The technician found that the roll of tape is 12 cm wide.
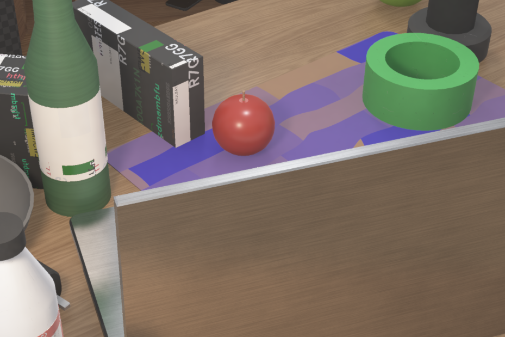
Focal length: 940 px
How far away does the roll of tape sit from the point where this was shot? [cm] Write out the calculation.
True span ≈ 12.0 cm (given)
Edges: (364, 74), (474, 88)
Span in pixels = √((474 − 364)² + (88 − 74)²) = 111 px
Depth = focal length × true span / span in pixels = 940 × 12.0 / 111 = 101.6 cm
